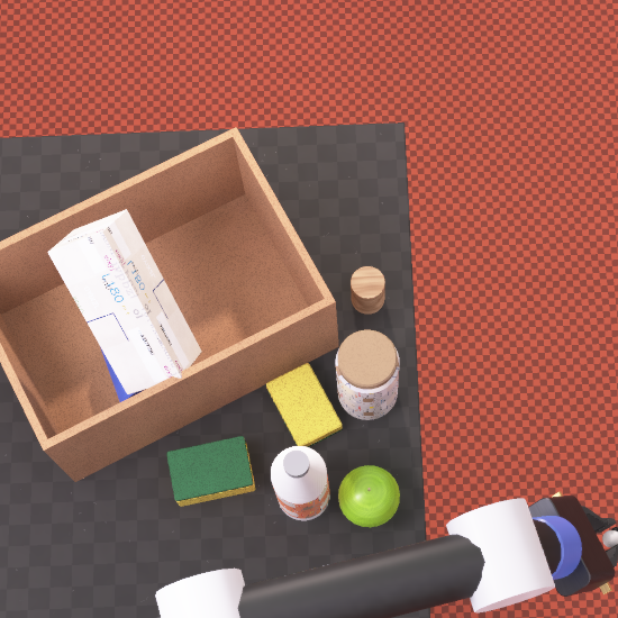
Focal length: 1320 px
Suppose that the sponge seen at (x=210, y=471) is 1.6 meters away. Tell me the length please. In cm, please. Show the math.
Distance from the camera ~ 160.0 cm (from the question)
Edges: (170, 479), (250, 463)
Apparent size = sqrt((250 - 170)**2 + (479 - 463)**2) = 82 px
Physical size = distance from the camera * apparent size / focal length = 160.0 * 82 / 1320 = 9.9 cm
